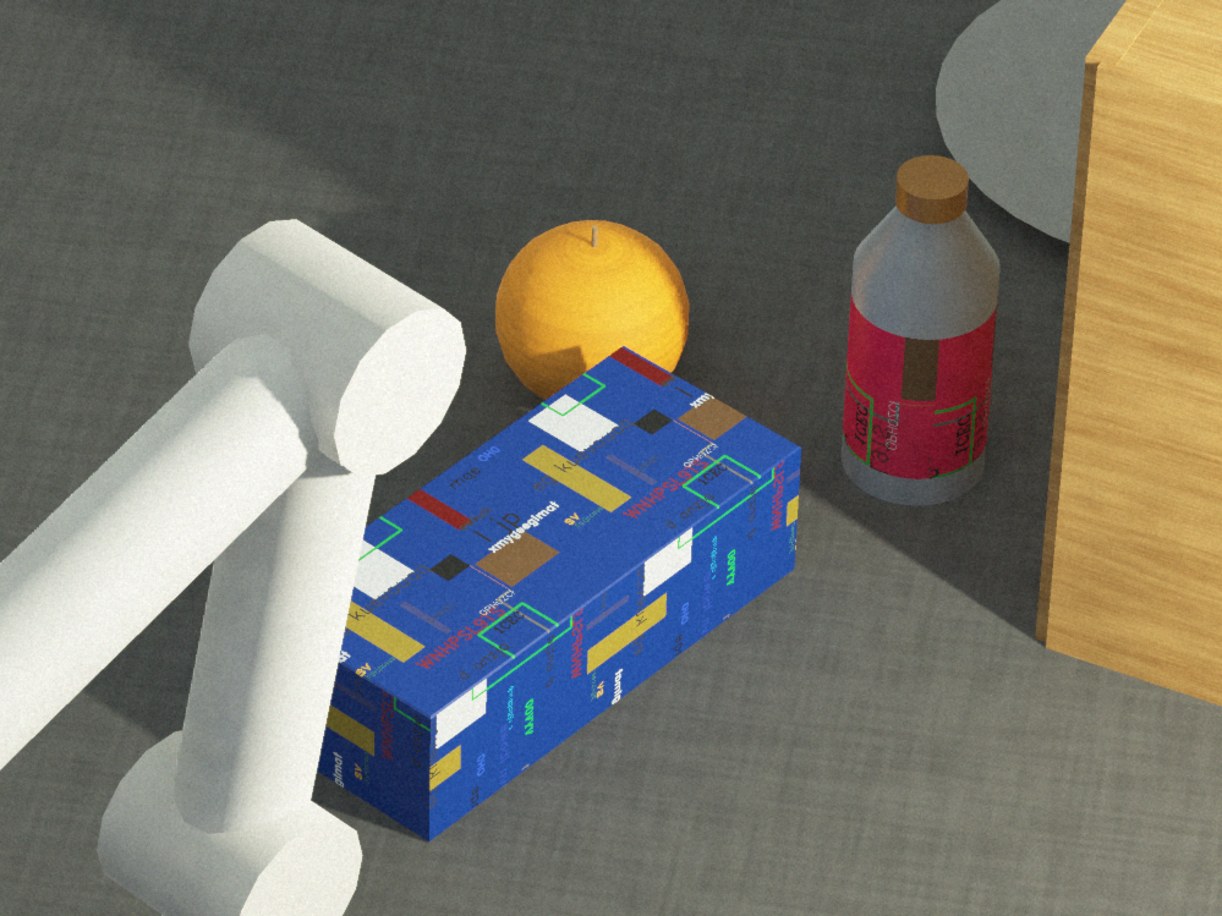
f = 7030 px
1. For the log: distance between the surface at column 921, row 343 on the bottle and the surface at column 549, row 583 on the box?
0.7 feet or so.
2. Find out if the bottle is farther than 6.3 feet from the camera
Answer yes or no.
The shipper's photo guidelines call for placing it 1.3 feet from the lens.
Yes.
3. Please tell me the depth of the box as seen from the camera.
About 9.4 feet from the camera.
